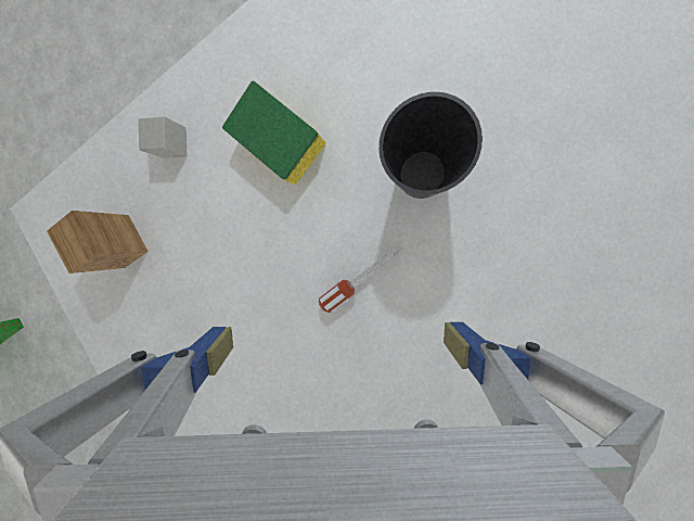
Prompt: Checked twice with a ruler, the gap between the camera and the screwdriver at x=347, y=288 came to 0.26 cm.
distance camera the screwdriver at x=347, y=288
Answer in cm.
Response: About 31.4 cm, going by the photo. Is 0.26 cm a typo?

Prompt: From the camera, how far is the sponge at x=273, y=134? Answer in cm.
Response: 30.2 cm

